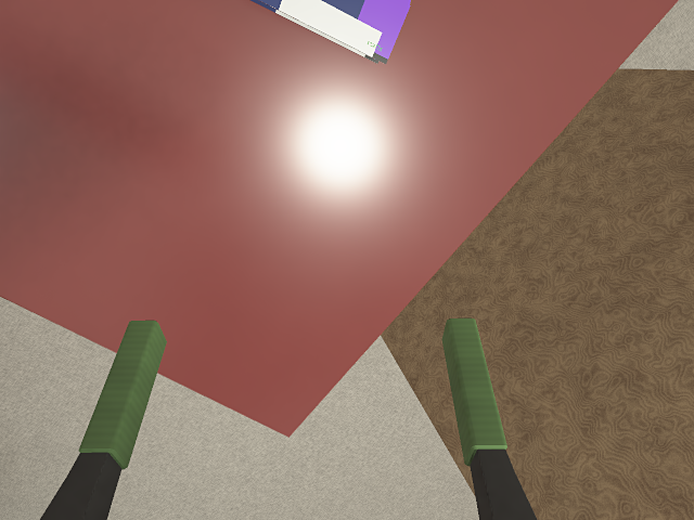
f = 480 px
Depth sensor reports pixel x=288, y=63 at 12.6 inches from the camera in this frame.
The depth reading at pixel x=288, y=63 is 12.6 inches.
